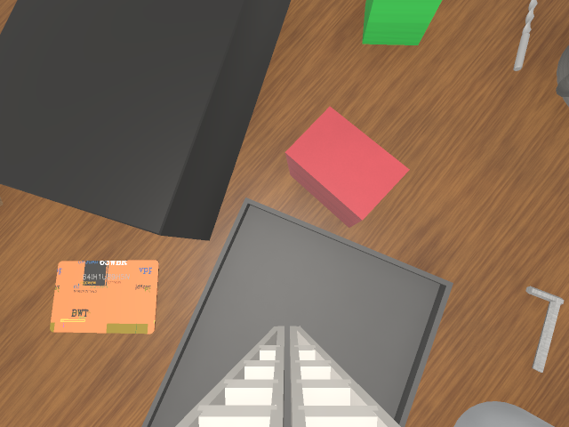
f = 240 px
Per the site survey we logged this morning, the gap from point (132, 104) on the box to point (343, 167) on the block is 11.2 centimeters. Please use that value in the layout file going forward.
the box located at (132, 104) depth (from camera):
12.2 centimeters.
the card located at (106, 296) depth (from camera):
16.7 centimeters.
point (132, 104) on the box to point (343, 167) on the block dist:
11.2 centimeters.
